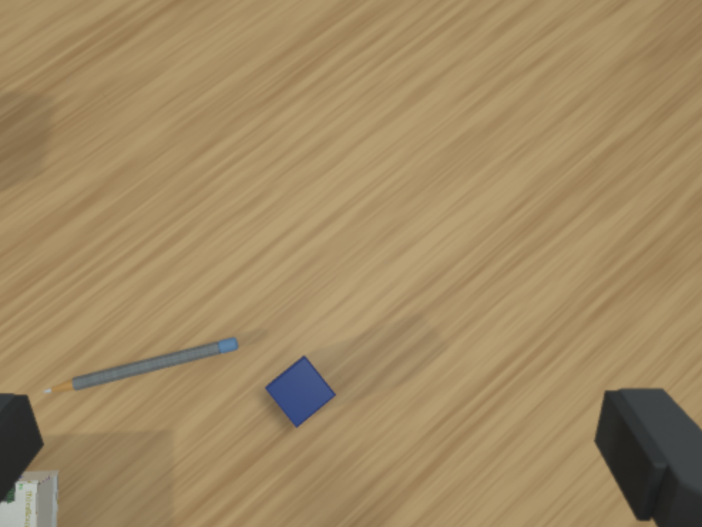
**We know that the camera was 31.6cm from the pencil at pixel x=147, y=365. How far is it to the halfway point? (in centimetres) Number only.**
15.8

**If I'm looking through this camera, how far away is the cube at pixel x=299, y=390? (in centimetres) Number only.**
30.3

